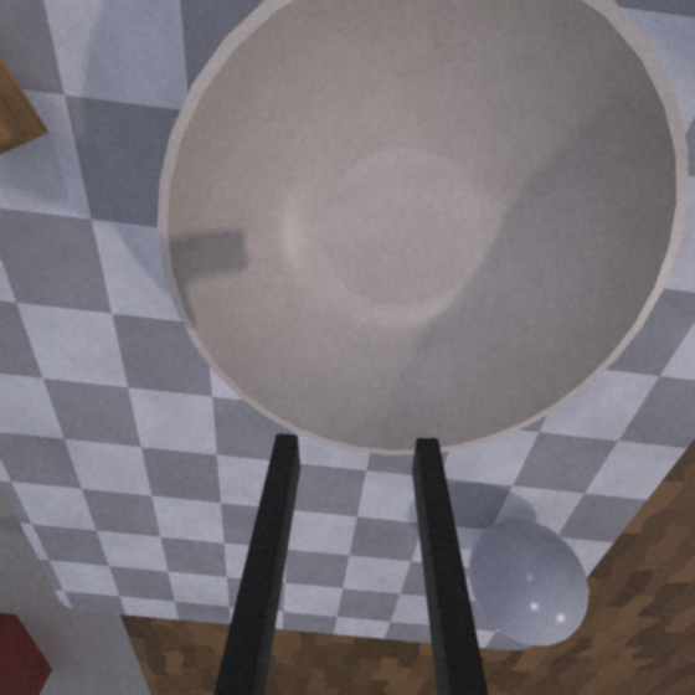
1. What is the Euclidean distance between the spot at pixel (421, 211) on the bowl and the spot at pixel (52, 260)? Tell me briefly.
About 0.165 m.
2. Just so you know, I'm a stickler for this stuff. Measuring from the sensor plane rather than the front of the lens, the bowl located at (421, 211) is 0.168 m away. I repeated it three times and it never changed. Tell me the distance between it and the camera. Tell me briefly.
The answer is 0.168 m.
